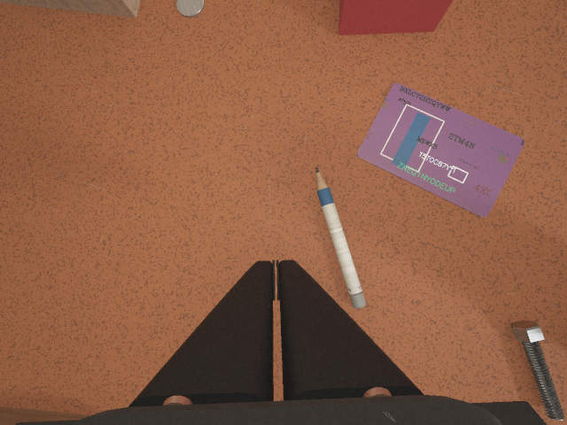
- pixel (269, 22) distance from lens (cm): 19.5
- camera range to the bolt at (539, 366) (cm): 15.6
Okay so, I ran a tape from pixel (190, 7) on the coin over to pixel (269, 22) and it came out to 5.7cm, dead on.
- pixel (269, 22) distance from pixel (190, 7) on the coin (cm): 5.7
